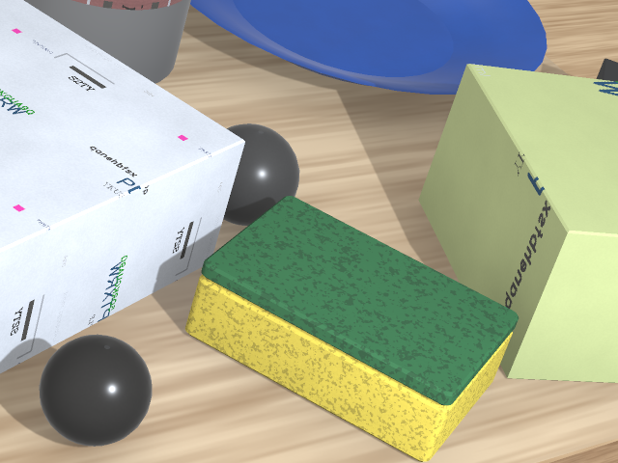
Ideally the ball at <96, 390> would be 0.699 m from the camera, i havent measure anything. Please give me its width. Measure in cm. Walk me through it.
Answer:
Depth ≈ 54.1 cm
Opposite edges: (40, 390), (152, 390)
Span in the image = 152 - 40 = 112 px
Focal length ≈ 1740 px
True span = depth * span in the image / focal length = 54.1 * 112 / 1740 = 3.5 cm
